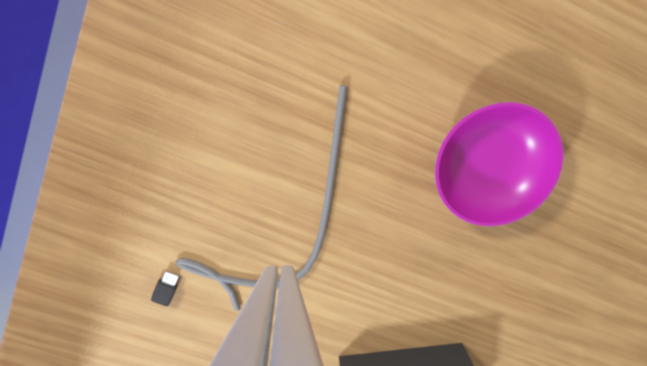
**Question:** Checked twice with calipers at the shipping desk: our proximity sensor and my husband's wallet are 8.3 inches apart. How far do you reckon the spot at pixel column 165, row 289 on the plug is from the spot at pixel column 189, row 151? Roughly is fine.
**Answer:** Approximately 5 inches.

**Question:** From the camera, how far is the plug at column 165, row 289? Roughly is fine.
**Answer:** Approximately 16 inches.

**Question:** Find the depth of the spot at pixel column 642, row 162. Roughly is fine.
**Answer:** Approximately 16 inches.

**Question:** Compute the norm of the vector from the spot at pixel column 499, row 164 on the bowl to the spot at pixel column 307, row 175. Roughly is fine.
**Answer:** Approximately 7 inches.

